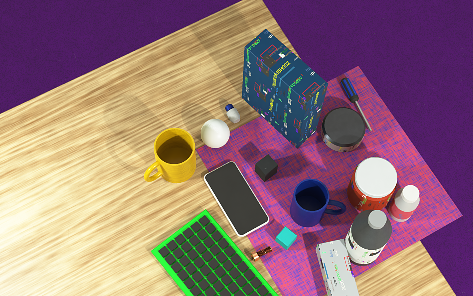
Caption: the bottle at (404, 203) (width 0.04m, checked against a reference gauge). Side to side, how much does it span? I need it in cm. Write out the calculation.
True size = 4.0 cm (as stated)
No estimate is needed, so the answer is 4.0 cm.
